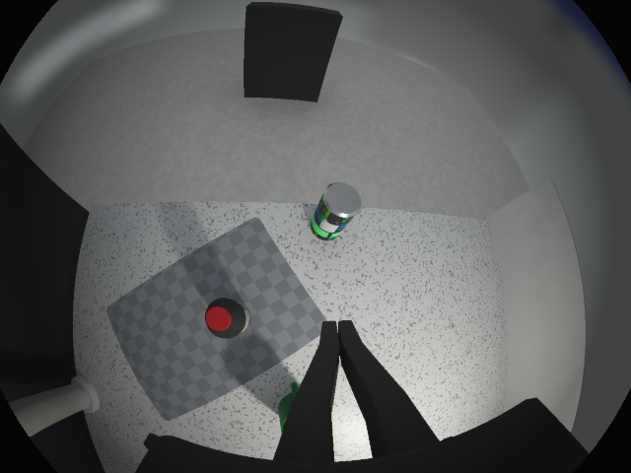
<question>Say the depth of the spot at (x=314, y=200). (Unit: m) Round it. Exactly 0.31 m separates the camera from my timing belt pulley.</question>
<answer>1.46 m</answer>
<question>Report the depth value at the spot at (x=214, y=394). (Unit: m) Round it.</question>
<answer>0.3 m</answer>
